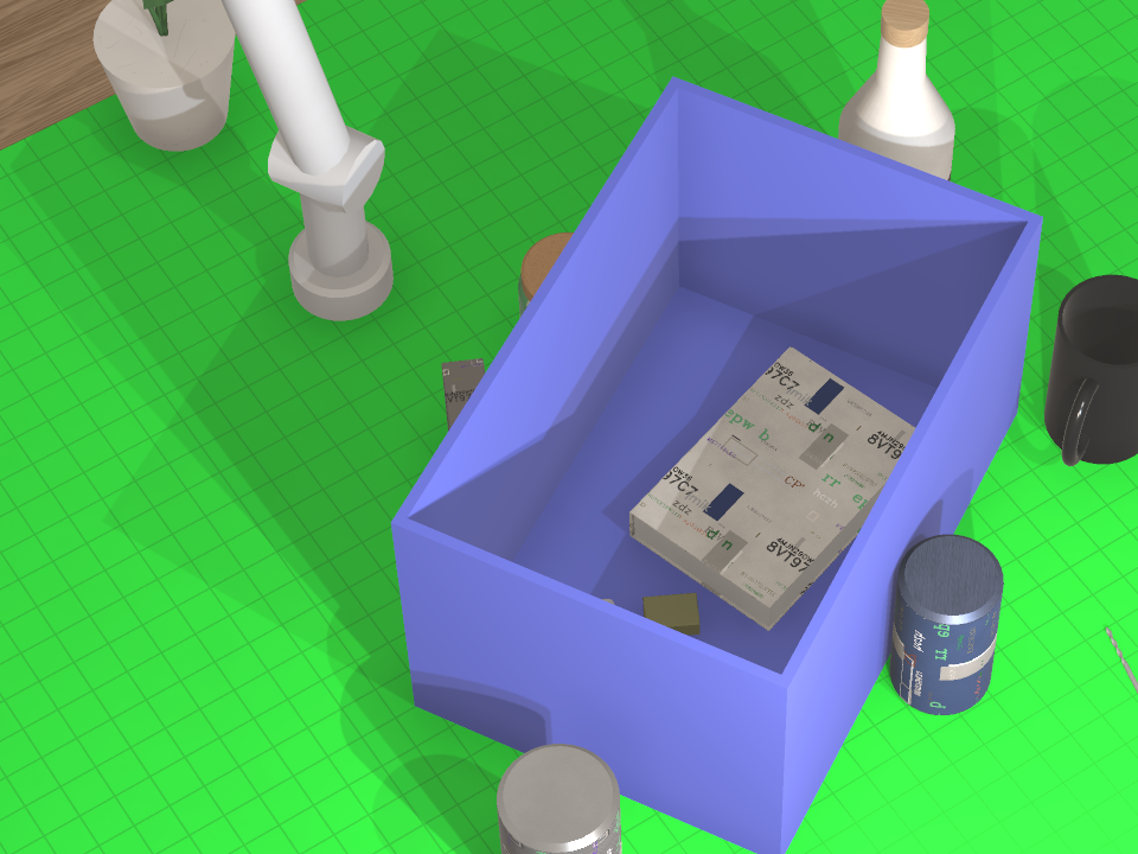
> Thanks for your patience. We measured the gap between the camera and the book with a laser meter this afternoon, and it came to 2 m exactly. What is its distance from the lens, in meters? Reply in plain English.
The camera is 2 m from the book.
